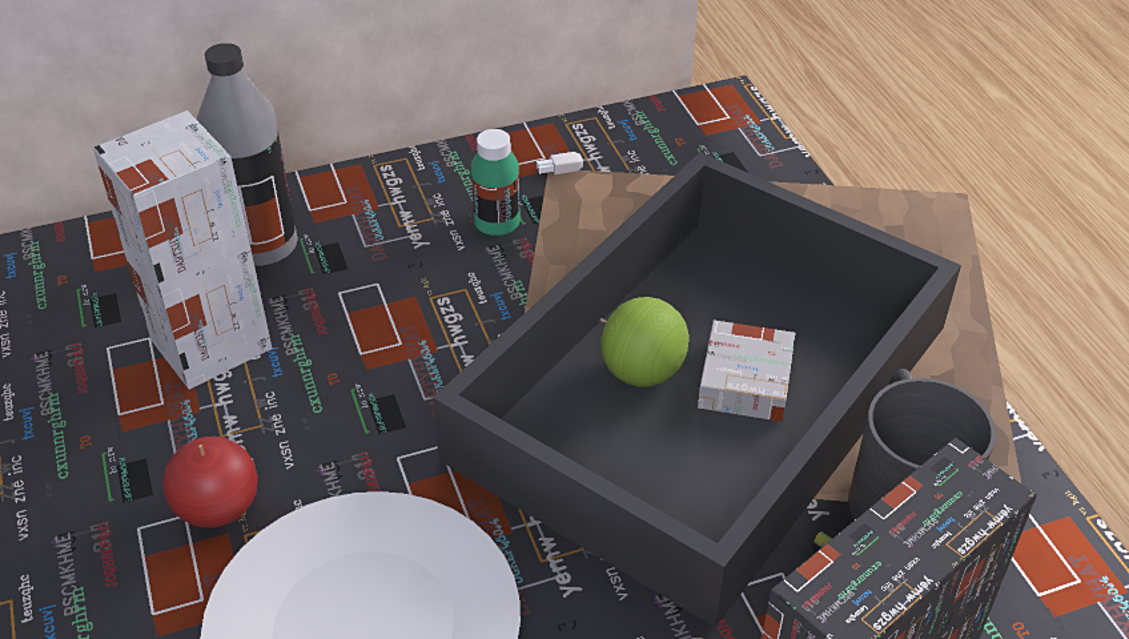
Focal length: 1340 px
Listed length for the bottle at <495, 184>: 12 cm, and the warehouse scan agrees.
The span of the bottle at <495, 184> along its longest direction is 12 cm.
